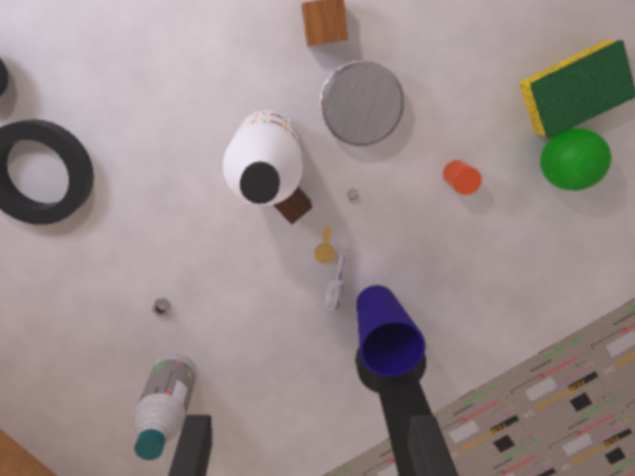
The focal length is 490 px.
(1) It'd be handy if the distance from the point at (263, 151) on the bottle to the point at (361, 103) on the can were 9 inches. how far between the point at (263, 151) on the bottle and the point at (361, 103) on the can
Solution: about 6 inches
